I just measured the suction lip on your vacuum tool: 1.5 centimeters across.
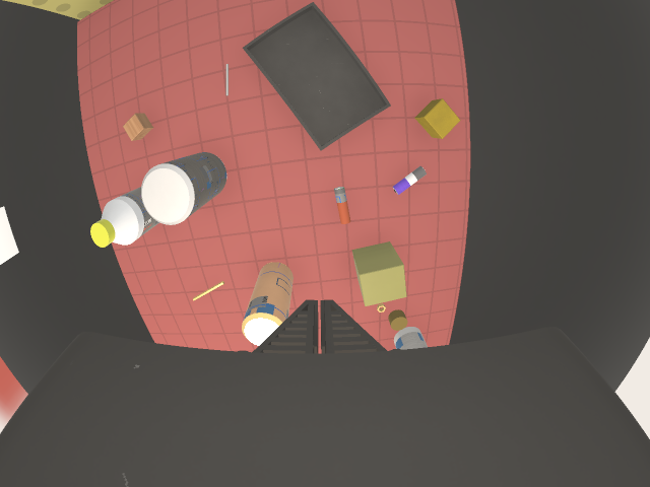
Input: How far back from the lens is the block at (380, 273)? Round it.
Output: 35 centimeters or so.
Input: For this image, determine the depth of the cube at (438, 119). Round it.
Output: 31 centimeters from the camera.
